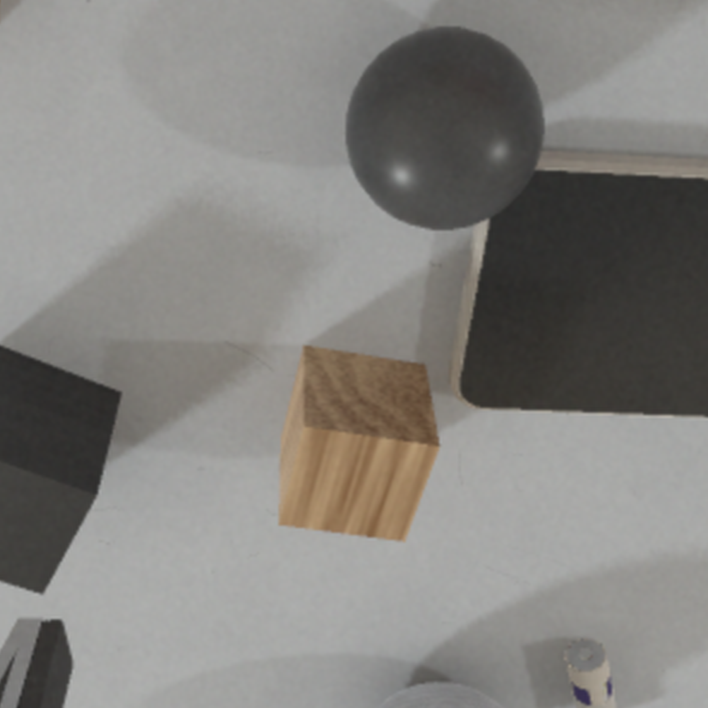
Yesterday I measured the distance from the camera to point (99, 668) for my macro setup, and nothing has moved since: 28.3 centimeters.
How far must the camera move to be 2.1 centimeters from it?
26.2 centimeters

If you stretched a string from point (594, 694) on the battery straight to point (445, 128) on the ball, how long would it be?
about 19.1 centimeters

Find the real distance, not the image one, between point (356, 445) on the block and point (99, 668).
about 13.5 centimeters

